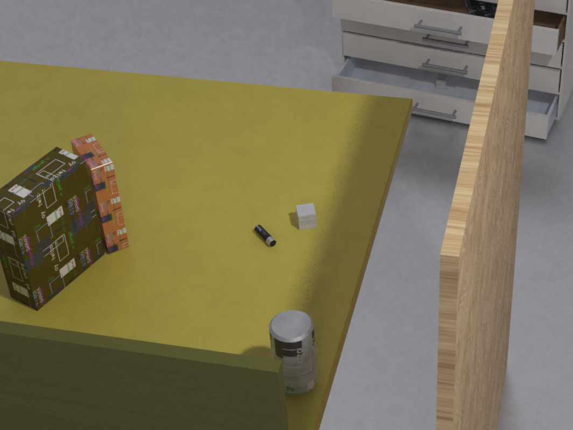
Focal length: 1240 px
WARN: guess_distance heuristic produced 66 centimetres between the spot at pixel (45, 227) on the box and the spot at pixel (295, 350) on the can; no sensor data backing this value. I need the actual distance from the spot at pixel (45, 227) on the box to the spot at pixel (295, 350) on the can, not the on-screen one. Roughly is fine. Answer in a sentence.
I'd say 47 centimetres.
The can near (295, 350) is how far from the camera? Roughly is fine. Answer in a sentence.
It's 181 centimetres away.
